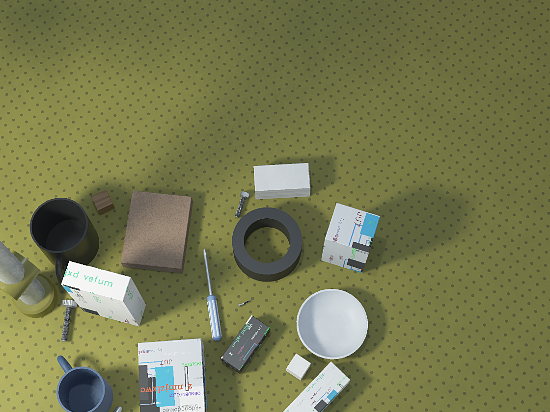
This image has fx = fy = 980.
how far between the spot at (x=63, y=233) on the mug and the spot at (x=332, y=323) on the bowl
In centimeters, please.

47

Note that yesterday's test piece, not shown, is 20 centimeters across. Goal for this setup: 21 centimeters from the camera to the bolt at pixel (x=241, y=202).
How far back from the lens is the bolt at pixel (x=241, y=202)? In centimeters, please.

165

